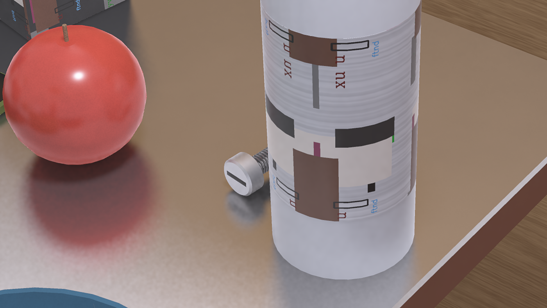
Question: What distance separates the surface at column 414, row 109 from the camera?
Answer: The range from the camera to the surface at column 414, row 109 is 70.8 cm.

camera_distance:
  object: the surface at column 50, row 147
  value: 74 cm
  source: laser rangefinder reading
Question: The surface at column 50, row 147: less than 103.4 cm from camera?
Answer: yes

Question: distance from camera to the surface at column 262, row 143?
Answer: Seen from the camera, the surface at column 262, row 143 lies at a depth of 78.1 cm.

